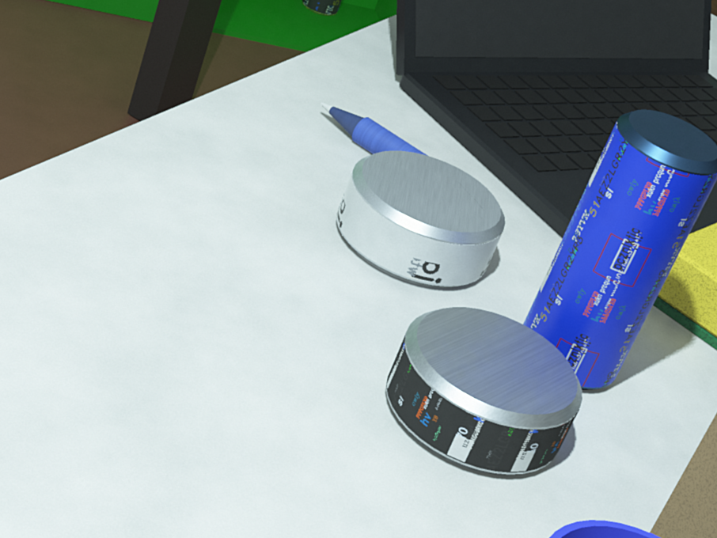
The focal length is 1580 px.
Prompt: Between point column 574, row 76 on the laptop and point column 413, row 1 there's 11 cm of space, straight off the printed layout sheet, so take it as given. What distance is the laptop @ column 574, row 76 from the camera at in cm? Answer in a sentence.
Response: Seen from the camera, the laptop @ column 574, row 76 lies at a depth of 80.8 cm.

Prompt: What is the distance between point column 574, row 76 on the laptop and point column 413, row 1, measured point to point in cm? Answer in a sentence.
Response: The direct distance between point column 574, row 76 on the laptop and point column 413, row 1 works out to 11 cm.

